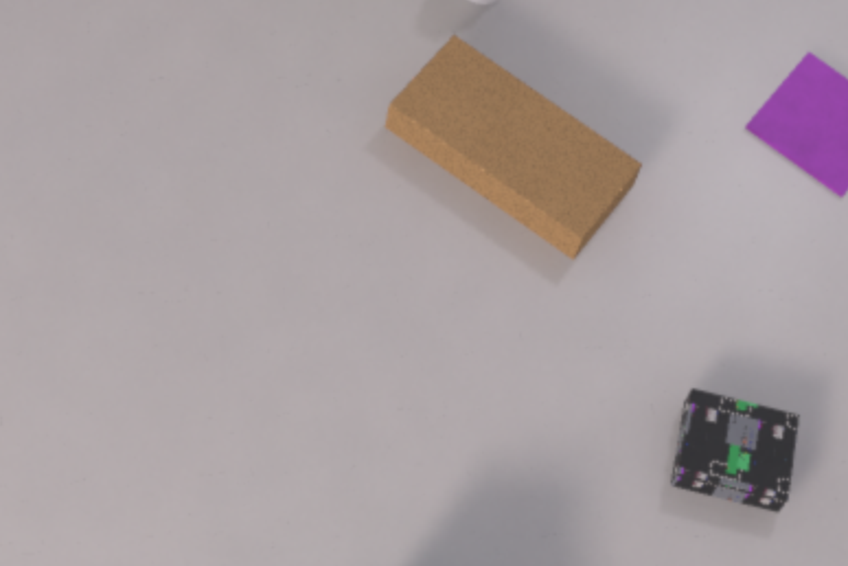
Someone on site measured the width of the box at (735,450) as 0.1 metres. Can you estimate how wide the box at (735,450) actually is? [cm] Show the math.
Real size = 10.0 cm (as stated)
Answer: 10.0 cm
